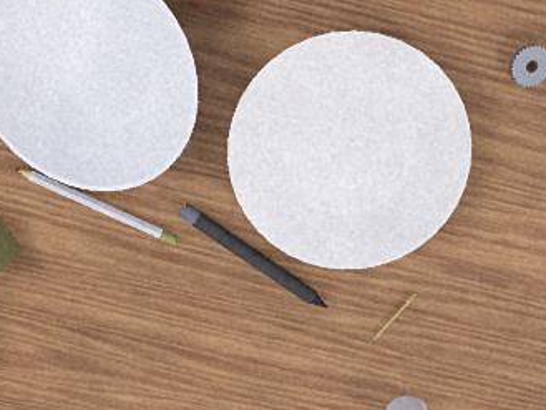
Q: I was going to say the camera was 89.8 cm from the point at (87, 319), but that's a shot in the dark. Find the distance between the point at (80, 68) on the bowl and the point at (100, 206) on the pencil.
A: Approximately 9.8 cm.
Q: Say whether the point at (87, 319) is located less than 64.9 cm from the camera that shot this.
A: Yes.
